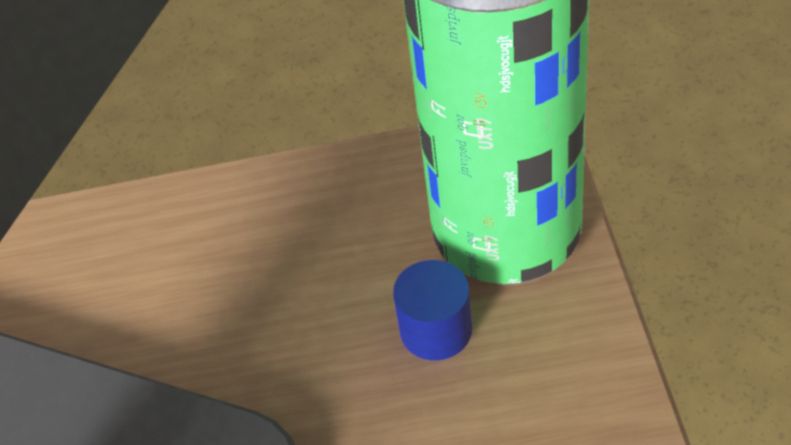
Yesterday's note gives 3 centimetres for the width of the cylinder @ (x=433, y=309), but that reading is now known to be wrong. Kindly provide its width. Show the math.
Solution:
Distance from the camera ≈ 38.6 cm
Edge pixels: (397, 315), (469, 304)
Size in pixels = √((469 - 397)² + (315 - 304)²) = 73 px
Focal length ≈ 1190 px
Physical size = distance from the camera × size in pixels / focal length = 38.6 × 73 / 1190 = 2.4 cm
